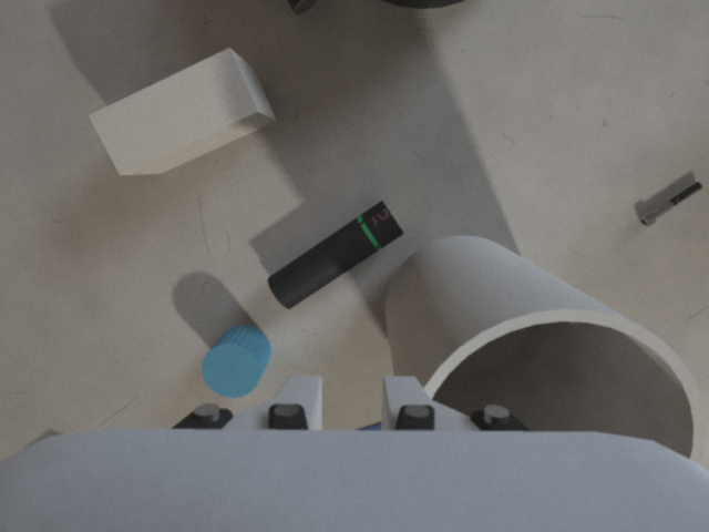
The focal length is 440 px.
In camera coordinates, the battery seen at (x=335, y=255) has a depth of 198 millimeters.
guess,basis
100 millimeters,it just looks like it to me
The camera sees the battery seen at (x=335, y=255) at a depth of 198 millimeters.
